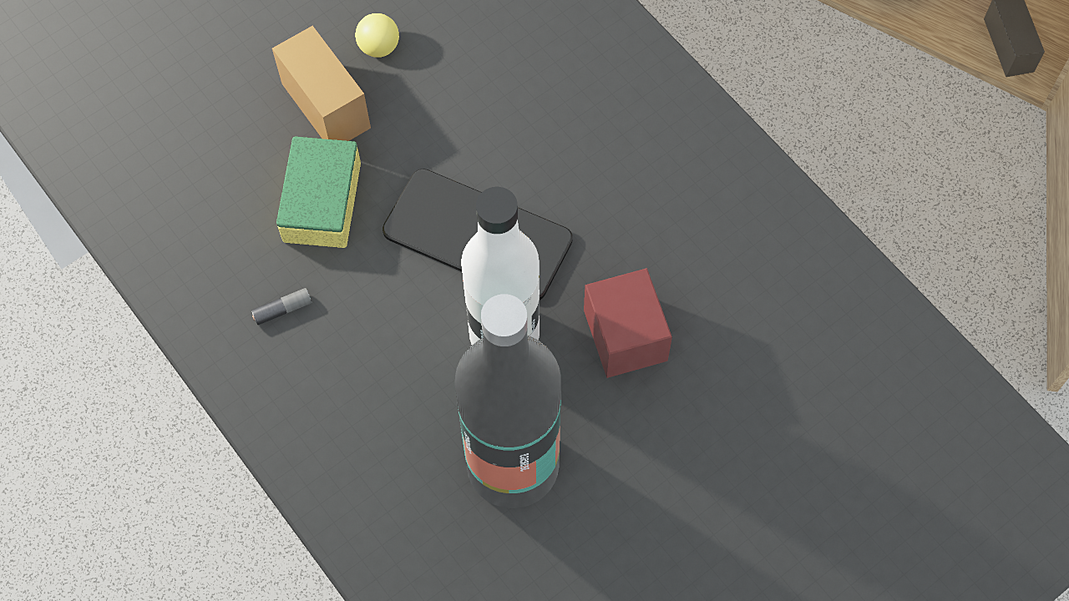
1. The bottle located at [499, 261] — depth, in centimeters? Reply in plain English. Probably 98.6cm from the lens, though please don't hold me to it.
Looks like 117.5cm.
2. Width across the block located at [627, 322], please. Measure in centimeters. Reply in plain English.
6cm
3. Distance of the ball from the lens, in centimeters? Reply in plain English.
It's about 142.3cm away.
